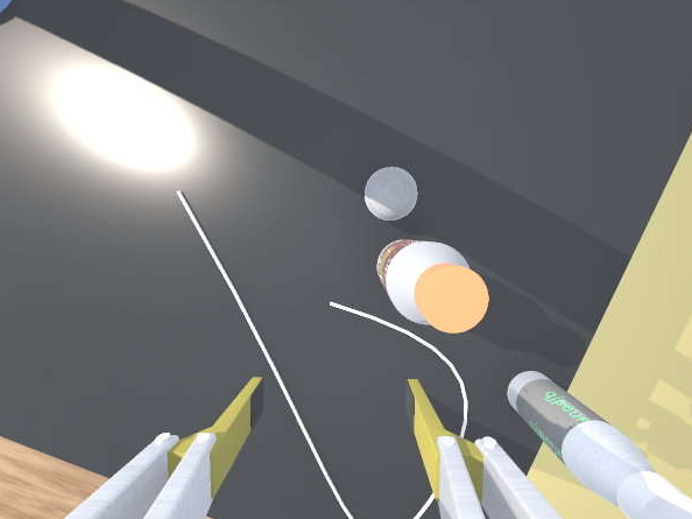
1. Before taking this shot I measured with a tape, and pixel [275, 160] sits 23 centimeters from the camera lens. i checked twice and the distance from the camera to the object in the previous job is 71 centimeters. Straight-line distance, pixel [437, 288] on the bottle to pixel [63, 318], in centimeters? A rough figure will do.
32
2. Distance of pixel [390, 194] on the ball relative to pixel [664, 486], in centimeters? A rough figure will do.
20
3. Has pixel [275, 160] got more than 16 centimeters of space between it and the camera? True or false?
true
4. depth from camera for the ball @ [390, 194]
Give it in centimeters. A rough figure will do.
19
